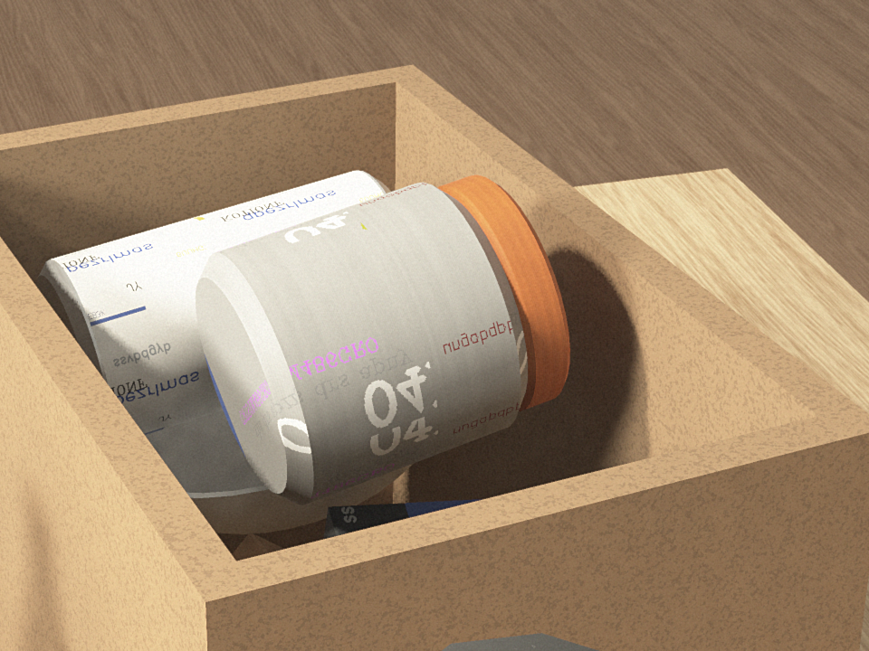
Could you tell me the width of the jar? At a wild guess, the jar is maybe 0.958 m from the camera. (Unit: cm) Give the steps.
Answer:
Distance ≈ 69.3 cm
Edges: (338, 209), (431, 456)
Apparent size = √((431 - 338)² + (456 - 209)²) = 264 px
Focal length ≈ 2260 px
Physical size = distance × apparent size / focal length = 69.3 × 264 / 2260 = 8.1 cm
